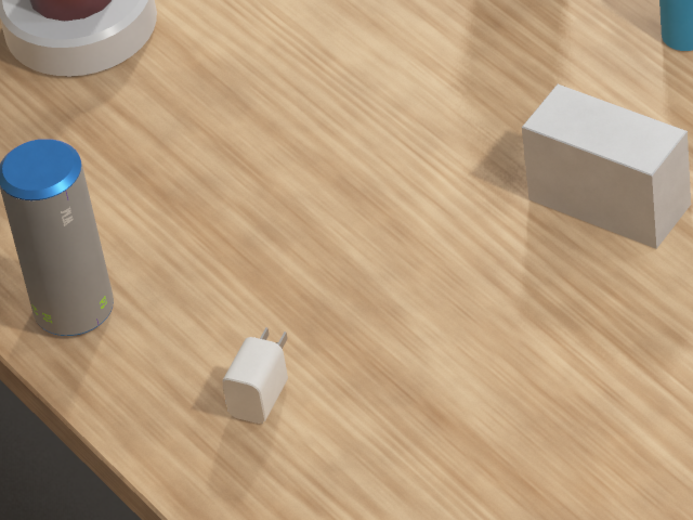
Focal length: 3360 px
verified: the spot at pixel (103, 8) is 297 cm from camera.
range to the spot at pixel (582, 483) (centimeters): 260
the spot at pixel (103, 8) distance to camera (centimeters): 297
